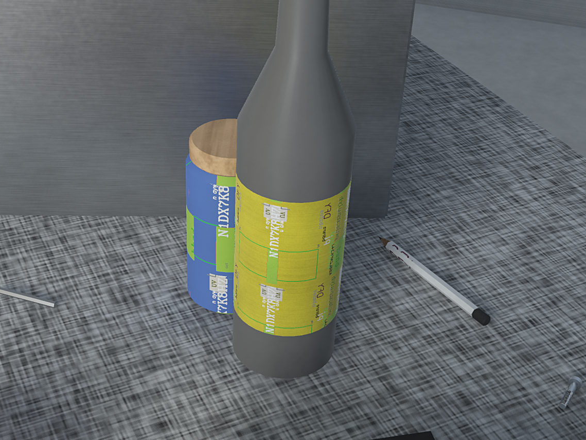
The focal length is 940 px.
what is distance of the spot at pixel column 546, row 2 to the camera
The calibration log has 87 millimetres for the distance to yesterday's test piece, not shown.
3390 millimetres.
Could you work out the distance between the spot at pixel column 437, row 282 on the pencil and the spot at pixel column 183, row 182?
233 millimetres.
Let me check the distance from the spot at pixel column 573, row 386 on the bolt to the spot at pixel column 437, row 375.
96 millimetres.
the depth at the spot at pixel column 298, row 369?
665 millimetres.
